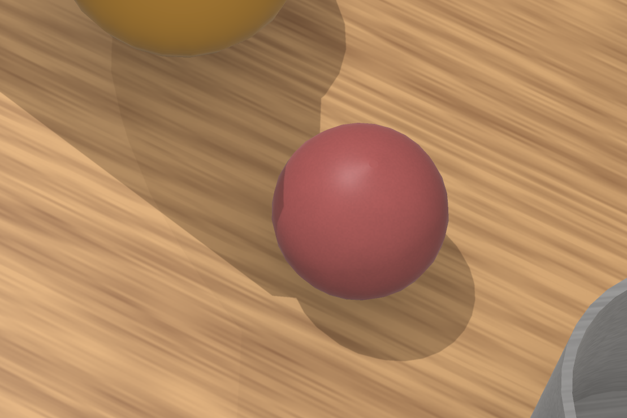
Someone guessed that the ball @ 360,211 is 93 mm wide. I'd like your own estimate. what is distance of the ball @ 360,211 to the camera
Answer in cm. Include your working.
Physical size ≈ 5.2 cm
Opposite edges: (297, 149), (422, 273)
Size in pixels = √((422 - 297)² + (273 - 149)²) = 176 px
Focal length ≈ 2070 px
Distance from the camera = focal length × physical size / size in pixels = 2070 × 5.2 / 176 = 61.2 cm
